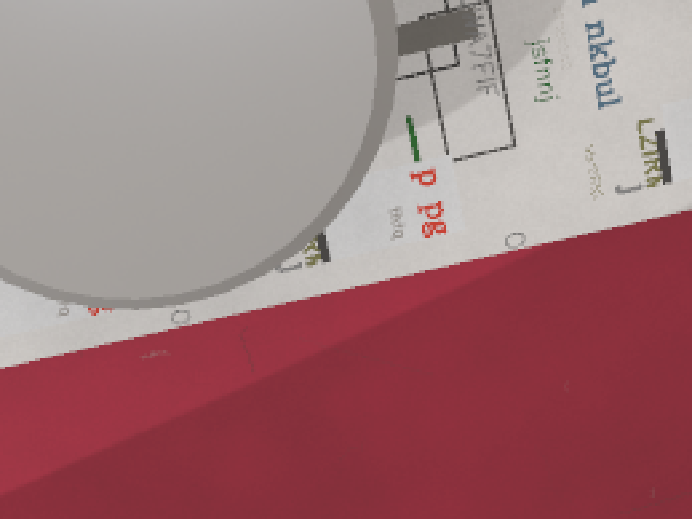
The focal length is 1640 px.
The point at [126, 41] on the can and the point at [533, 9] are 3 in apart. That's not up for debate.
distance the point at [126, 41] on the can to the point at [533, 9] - 3 in.
